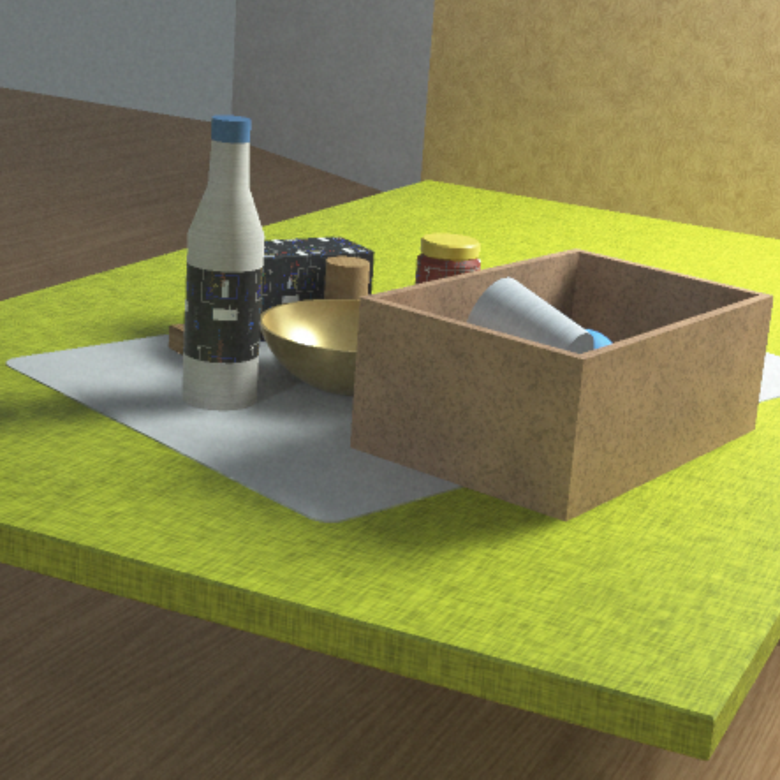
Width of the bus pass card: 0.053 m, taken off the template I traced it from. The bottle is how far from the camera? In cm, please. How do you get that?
Real size ≈ 5.9 cm
Opposite edges: (186, 261), (262, 264)
Apparent size = √((262 - 186)² + (264 - 261)²) = 76 px
Focal length ≈ 1560 px
Depth = focal length × real size / apparent size = 1560 × 5.9 / 76 = 121.1 cm
